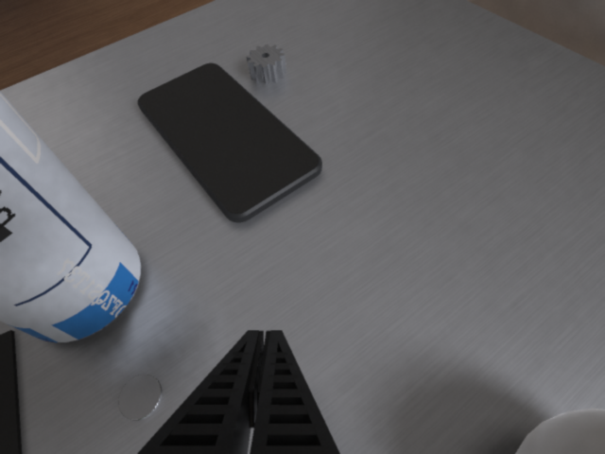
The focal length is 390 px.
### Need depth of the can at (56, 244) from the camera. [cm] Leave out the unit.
15

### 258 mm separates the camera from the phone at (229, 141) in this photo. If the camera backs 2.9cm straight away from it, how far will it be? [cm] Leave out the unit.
28.7

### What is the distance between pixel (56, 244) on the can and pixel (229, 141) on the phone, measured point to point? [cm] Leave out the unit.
13.4

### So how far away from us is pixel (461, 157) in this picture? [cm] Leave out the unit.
24.7

